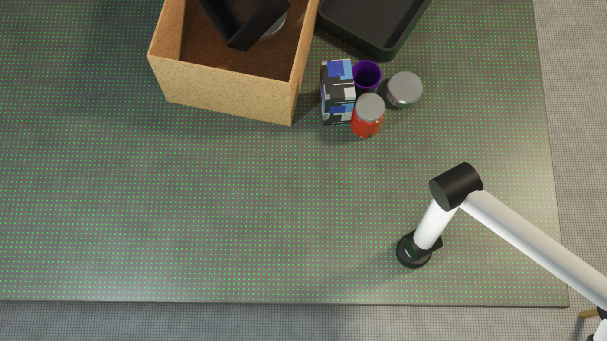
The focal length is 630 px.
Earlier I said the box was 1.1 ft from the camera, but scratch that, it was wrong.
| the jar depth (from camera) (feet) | 4.5 |
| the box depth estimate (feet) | 4.4 |
